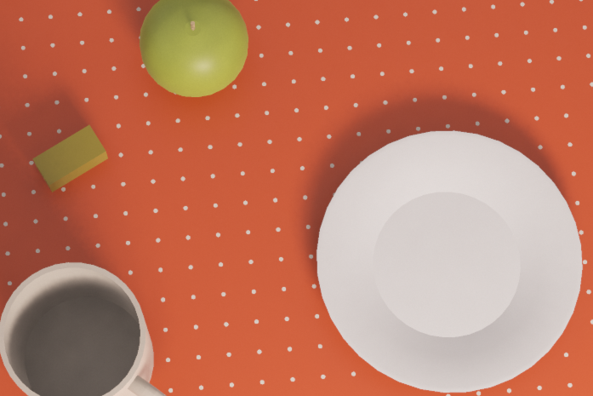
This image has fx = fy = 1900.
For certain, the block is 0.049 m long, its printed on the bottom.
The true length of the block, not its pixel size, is 0.049 m.
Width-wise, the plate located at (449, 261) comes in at 0.193 m.
